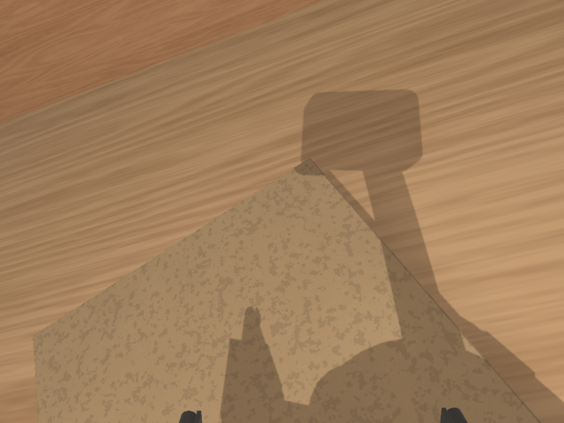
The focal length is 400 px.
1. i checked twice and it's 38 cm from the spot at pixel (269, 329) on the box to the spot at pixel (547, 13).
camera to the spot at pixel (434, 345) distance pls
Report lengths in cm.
19.4
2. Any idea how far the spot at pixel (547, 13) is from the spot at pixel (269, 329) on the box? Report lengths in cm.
38
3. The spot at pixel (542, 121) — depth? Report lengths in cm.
30.5
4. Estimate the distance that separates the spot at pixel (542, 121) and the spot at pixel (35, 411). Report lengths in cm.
45.1
